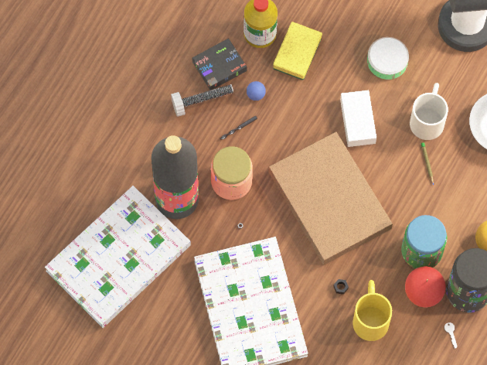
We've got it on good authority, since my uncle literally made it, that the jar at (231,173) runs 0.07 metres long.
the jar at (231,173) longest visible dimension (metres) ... 0.07
